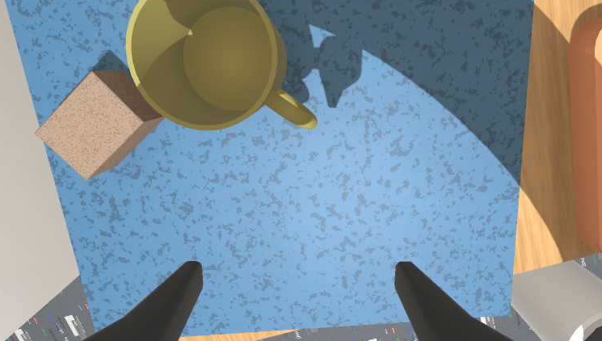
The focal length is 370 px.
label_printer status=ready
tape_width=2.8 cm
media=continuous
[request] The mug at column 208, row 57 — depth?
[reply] 29.8 cm.
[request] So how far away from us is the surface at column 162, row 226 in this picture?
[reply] 33.8 cm.
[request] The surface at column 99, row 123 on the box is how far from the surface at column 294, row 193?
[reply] 15.8 cm.
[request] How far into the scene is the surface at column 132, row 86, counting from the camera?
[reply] 29.7 cm.
